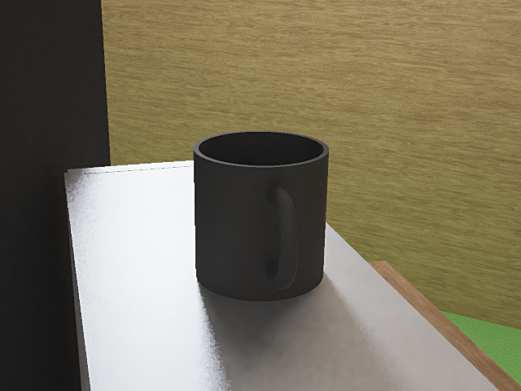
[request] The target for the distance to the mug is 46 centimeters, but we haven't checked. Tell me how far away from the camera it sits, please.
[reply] Around 40.4 centimeters.
